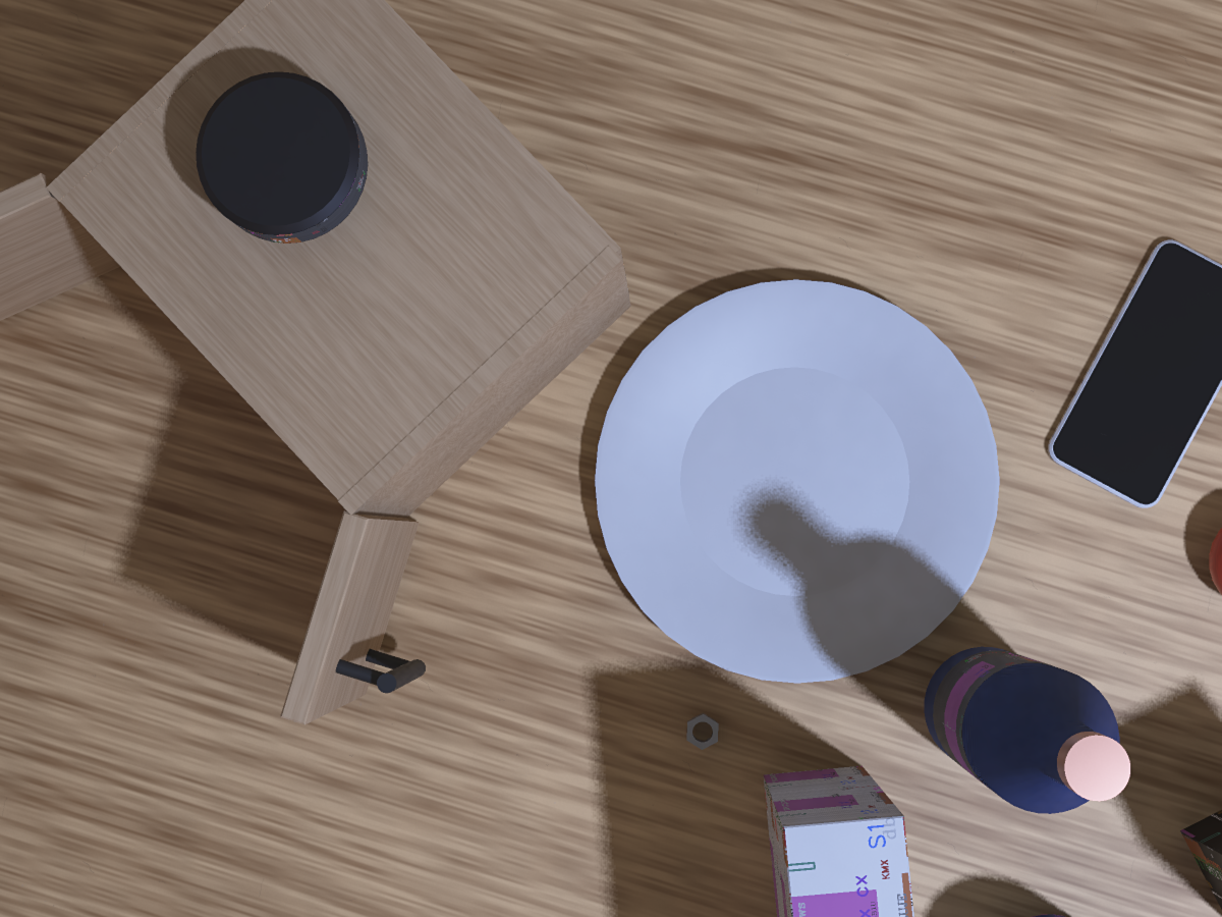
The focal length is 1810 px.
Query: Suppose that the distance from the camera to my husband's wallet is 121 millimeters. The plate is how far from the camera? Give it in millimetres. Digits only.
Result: 1138
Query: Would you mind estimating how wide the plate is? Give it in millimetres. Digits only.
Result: 248
